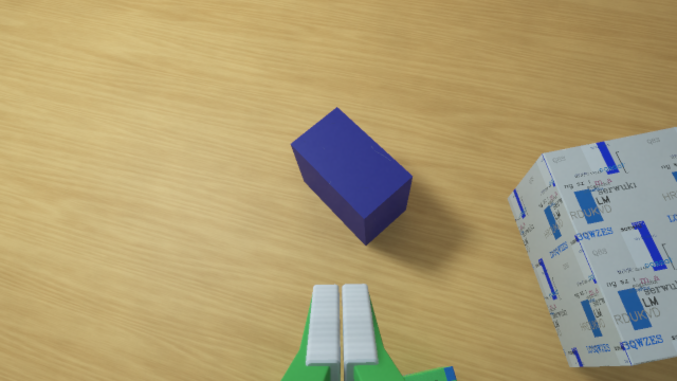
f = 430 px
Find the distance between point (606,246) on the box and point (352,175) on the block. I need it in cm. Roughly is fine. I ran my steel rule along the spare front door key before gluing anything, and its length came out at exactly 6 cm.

Roughly 16 cm

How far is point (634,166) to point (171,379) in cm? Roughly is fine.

Roughly 34 cm

